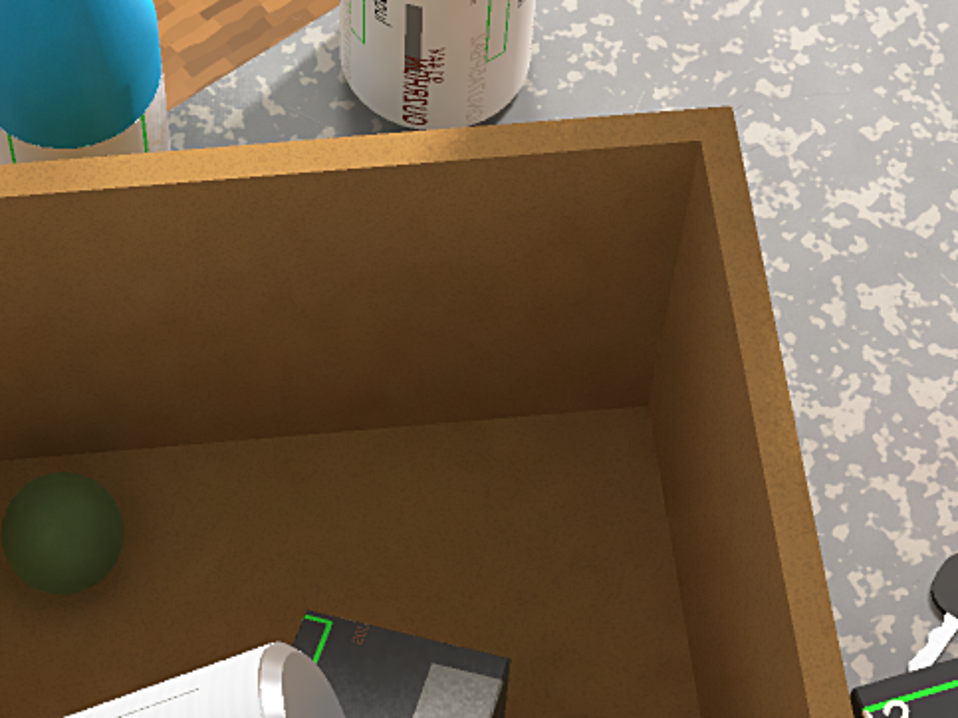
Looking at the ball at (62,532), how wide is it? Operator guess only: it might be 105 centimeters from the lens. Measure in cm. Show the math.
Depth ~ 89.3 cm
Opposite edges: (19, 576), (104, 491)
Apparent size = sqrt((104 - 19)**2 + (576 - 491)**2) = 120 px
Focal length ~ 2770 px
Physical size = depth * apparent size / focal length = 89.3 * 120 / 2770 = 3.9 cm
